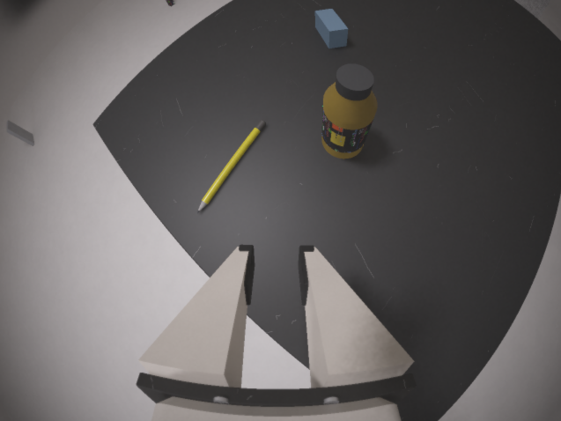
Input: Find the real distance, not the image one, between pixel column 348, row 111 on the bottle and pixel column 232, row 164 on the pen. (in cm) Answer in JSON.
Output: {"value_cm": 14.2}
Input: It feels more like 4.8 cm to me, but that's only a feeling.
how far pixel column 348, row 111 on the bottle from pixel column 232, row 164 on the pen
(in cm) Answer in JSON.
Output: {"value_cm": 14.2}
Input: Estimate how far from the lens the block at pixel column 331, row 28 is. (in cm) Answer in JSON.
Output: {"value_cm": 27.1}
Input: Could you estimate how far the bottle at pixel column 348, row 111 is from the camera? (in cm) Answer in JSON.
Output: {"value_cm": 18.5}
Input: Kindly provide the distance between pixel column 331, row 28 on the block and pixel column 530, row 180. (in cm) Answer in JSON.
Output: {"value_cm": 35.8}
